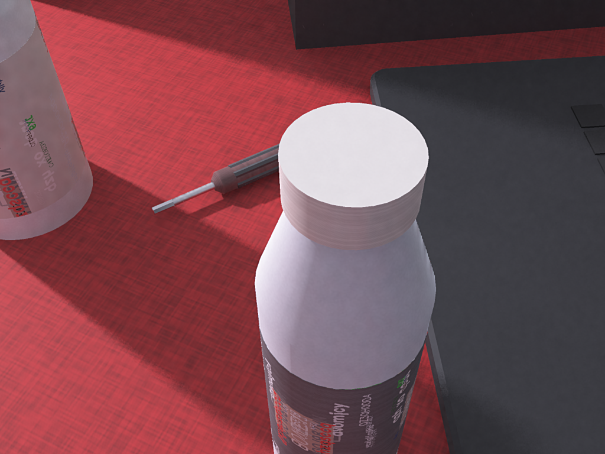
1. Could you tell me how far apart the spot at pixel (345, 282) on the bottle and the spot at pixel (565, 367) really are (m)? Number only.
0.146
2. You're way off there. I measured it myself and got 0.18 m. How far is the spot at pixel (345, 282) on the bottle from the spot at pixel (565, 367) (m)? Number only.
0.18
